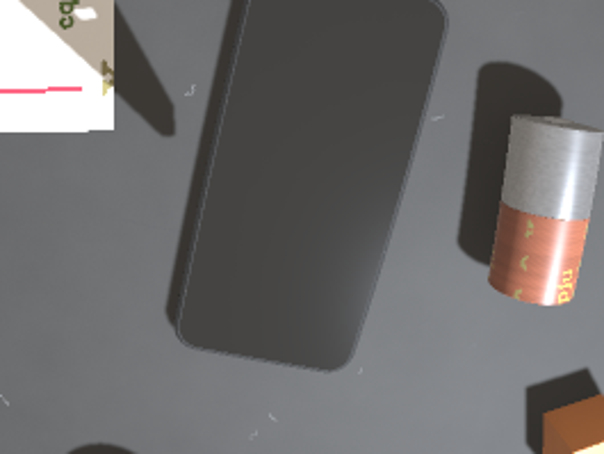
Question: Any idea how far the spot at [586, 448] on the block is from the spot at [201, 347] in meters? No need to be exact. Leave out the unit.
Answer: 0.16

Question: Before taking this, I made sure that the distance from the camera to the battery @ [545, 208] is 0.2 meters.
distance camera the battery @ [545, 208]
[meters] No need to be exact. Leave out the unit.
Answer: 0.2

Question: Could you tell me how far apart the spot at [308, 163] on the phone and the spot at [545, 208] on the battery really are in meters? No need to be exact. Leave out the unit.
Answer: 0.08

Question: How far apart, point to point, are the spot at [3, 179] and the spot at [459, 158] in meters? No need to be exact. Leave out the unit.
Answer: 0.16

